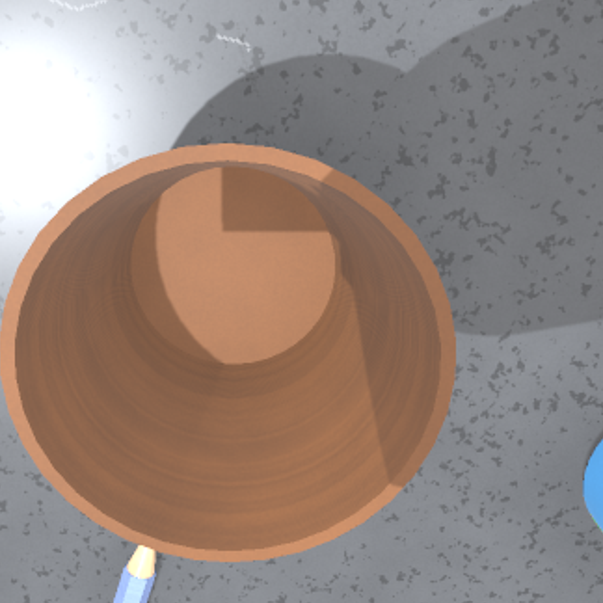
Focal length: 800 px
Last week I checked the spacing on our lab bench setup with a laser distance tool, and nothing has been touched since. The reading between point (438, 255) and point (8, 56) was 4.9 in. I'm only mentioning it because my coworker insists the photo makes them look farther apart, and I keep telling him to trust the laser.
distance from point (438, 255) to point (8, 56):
4.9 in
